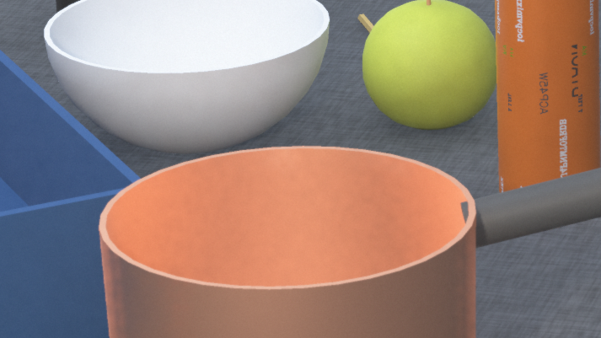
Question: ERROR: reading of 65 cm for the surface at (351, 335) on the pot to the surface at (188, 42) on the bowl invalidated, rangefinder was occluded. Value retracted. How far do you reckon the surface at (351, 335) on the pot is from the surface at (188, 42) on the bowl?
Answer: around 52 cm

